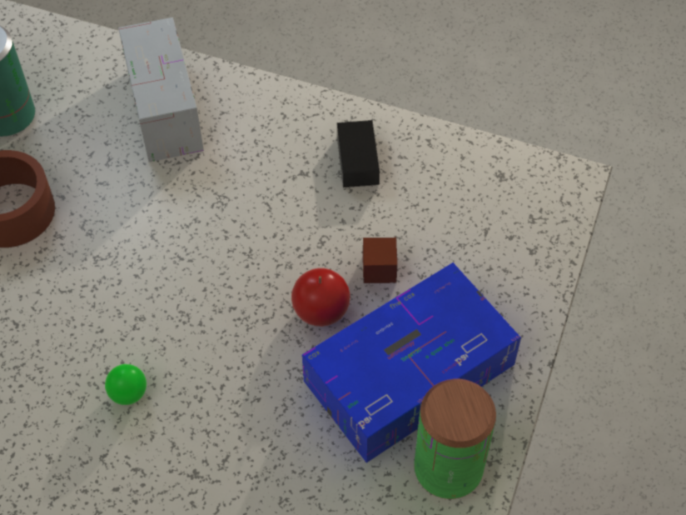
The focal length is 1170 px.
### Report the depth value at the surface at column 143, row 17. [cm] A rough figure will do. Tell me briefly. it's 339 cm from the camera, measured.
339 cm from the camera.

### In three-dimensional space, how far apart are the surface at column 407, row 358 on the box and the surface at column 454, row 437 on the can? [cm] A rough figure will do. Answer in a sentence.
It comes to 18 cm.

